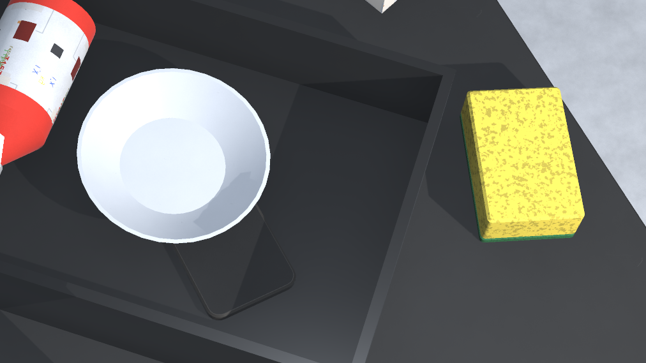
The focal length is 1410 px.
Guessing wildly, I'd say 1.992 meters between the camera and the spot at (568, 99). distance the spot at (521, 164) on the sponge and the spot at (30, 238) about 0.368 meters
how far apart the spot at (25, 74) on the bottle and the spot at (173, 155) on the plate about 0.125 meters
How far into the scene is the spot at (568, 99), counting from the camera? about 2.088 meters
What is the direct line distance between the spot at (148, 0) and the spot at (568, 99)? about 1.128 meters
